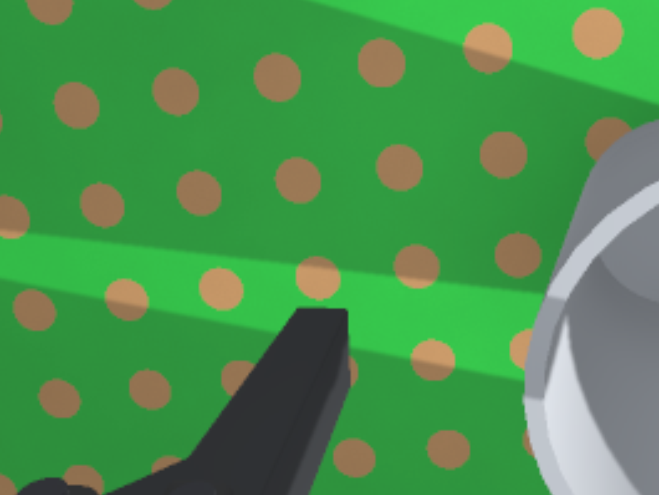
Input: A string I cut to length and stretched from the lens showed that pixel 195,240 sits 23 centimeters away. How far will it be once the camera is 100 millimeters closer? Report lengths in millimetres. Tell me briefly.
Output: Going by the figure you gave, it's 130 millimeters.
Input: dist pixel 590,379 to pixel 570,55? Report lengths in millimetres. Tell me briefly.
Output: It comes to 83 millimeters.
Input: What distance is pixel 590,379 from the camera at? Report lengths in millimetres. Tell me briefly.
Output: That's 149 millimeters.
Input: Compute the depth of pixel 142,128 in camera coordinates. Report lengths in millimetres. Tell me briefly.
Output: That's 223 millimeters.
